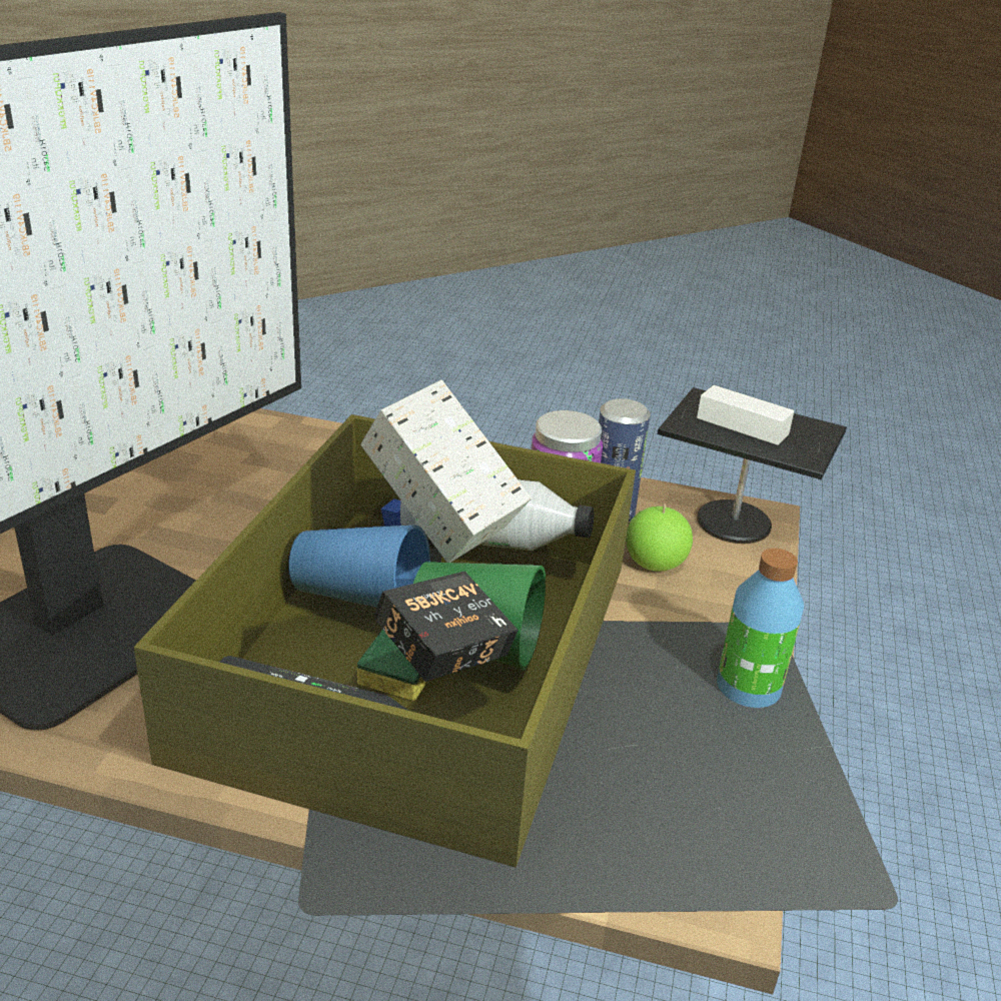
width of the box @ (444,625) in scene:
3.5 inches
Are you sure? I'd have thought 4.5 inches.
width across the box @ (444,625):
3.5 inches
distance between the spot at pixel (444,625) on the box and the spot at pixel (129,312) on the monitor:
14.6 inches
